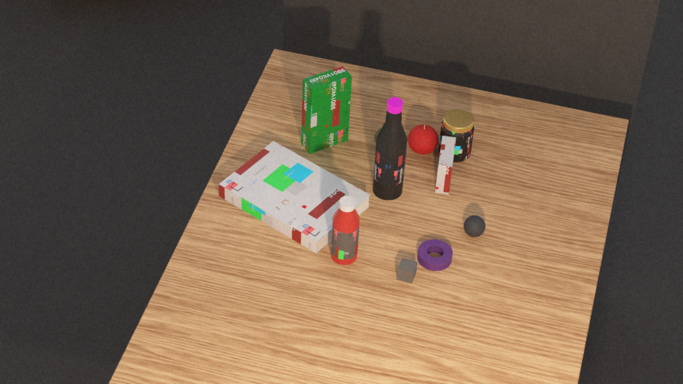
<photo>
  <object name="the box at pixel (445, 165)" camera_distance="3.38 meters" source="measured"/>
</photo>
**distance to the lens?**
3.38 meters.

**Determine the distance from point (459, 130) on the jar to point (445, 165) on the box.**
0.11 meters.

